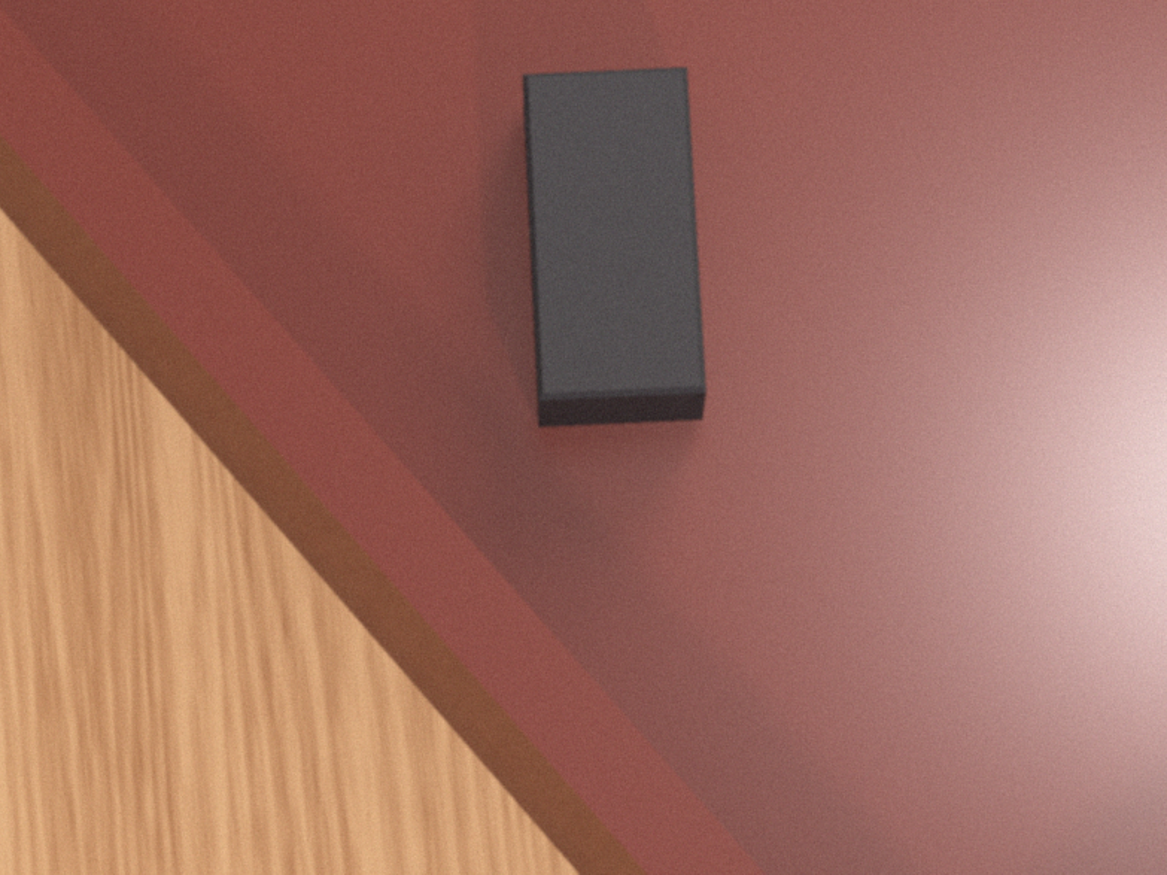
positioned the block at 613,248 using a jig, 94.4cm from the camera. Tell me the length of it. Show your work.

Distance from the camera ≈ 94.4 cm, as given
Endpoints: (606, 70), (622, 423)
Size in pixels = √((622 − 606)² + (423 − 70)²) = 353 px
Focal length ≈ 4160 px
True size = distance from the camera × size in pixels / focal length = 94.4 × 353 / 4160 = 8.0 cm
